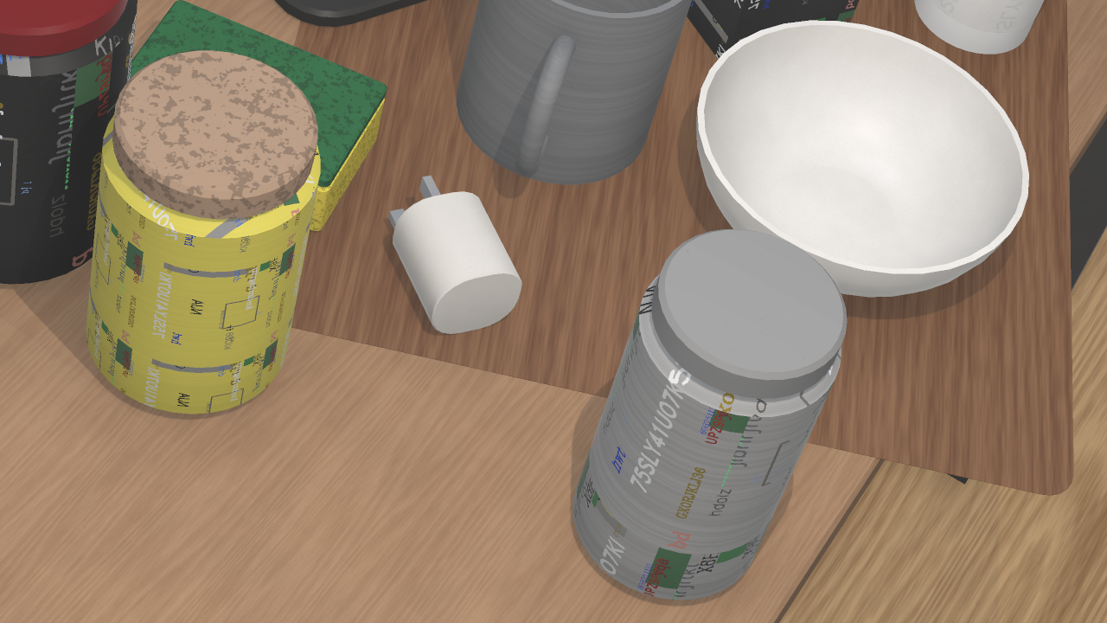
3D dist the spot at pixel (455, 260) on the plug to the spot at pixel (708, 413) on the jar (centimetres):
17.8
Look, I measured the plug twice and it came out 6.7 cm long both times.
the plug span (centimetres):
6.7
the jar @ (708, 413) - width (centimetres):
7.4
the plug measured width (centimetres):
4
